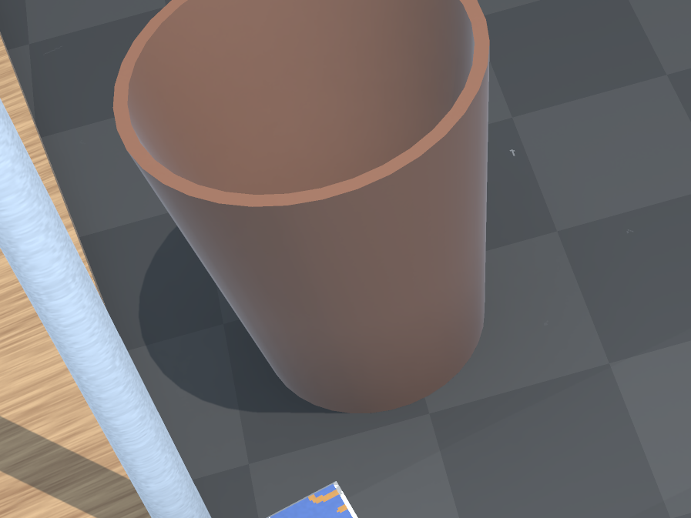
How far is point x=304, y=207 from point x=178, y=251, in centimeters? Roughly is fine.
12
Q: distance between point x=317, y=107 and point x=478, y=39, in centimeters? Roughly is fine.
6
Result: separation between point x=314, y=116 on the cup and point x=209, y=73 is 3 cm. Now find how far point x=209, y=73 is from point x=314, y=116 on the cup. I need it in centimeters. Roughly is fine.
3
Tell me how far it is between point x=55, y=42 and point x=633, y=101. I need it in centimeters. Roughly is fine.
17
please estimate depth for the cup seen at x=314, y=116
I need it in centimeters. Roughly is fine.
35
